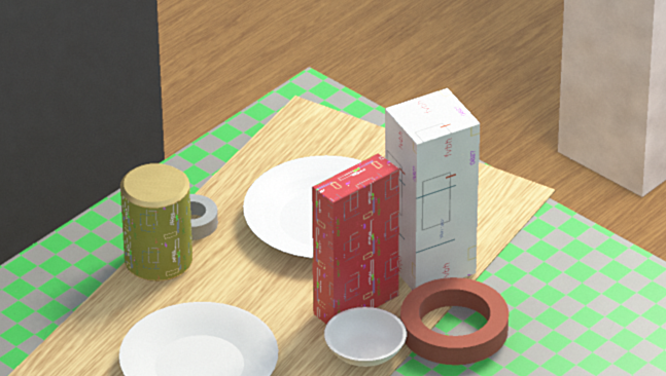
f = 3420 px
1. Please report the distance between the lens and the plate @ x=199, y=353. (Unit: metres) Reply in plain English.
Around 3.59 m.
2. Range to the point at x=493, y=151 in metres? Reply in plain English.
5.13 m.
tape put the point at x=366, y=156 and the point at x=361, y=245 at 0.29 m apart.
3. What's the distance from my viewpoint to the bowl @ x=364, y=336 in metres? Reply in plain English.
3.56 m from the camera.
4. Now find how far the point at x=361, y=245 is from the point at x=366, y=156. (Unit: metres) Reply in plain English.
From what you told me, 0.29 m.
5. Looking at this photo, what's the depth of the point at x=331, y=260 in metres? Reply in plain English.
That's 3.52 m.
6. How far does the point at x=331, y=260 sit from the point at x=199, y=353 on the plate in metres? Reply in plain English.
I get 0.17 m.
